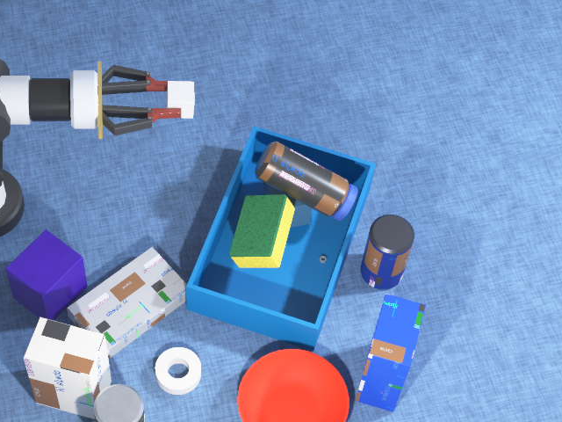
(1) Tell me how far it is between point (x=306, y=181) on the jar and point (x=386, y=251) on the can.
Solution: 0.16 m
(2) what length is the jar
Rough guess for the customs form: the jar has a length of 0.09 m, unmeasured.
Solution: 0.15 m
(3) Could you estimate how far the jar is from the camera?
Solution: 1.84 m
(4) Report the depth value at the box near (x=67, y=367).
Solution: 1.64 m
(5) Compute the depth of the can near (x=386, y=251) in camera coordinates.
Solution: 1.81 m
